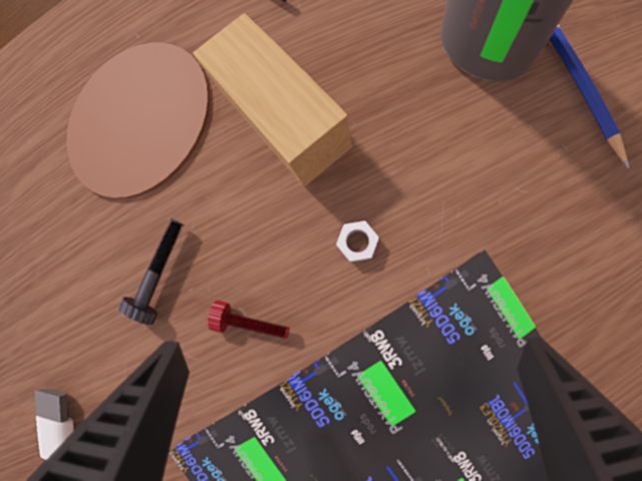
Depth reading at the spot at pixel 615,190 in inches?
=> 7.3
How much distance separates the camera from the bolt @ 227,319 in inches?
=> 7.5
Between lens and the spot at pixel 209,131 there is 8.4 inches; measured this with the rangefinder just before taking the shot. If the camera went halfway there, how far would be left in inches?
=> 4.2
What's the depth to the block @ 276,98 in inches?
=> 6.7
